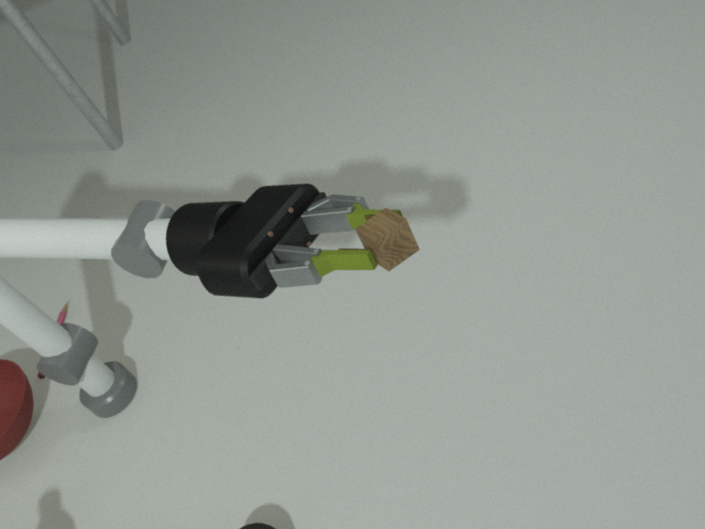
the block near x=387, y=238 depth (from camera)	629 millimeters
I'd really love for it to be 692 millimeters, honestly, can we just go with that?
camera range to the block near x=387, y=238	629 millimeters
